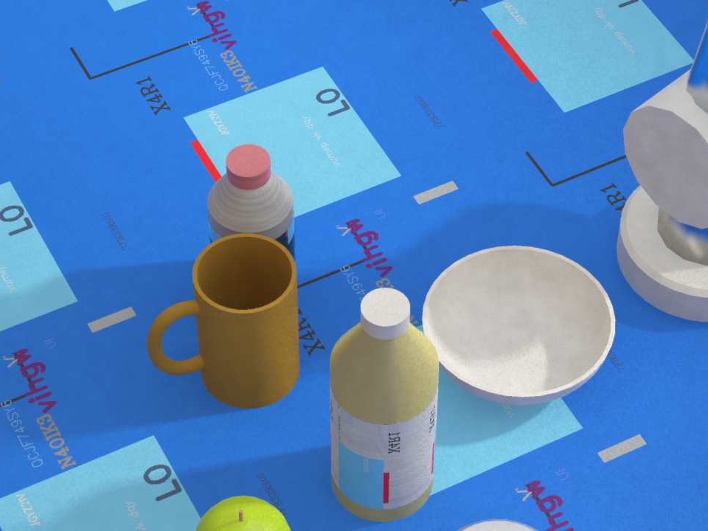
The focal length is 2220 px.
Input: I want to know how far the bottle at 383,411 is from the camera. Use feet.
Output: Close to 4.5 feet.
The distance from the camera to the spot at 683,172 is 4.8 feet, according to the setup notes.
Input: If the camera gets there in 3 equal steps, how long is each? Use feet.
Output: Going by the figure you gave, it's 1.6 feet.
